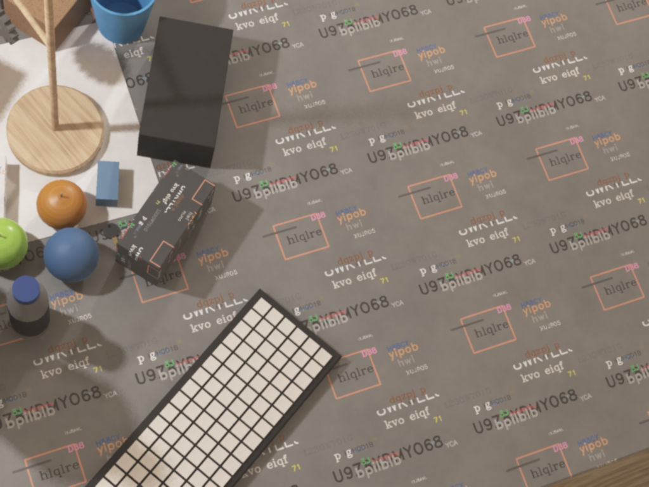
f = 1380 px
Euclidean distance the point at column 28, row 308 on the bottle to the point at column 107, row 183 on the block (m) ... 0.22
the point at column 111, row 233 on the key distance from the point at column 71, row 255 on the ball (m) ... 0.09
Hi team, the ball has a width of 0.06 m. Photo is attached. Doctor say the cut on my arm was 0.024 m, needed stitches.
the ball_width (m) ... 0.06
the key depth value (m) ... 1.6
